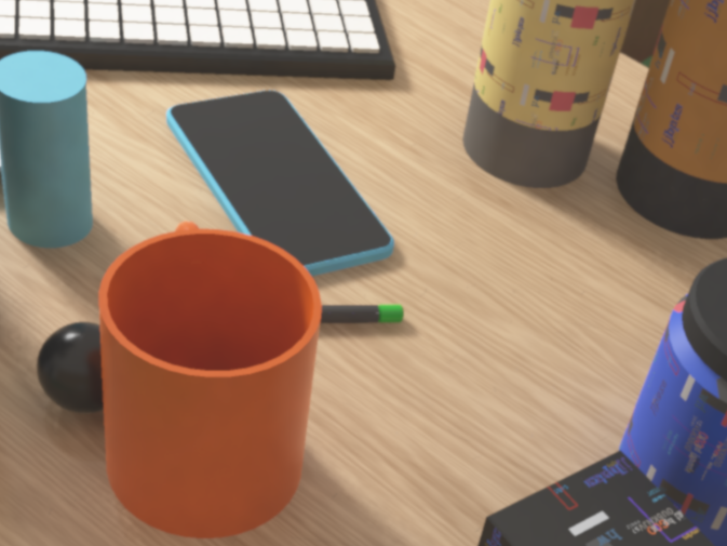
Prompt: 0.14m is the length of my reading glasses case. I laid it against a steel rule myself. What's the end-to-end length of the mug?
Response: 0.126m

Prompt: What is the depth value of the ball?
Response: 0.538m

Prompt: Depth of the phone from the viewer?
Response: 0.689m

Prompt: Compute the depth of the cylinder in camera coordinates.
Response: 0.59m

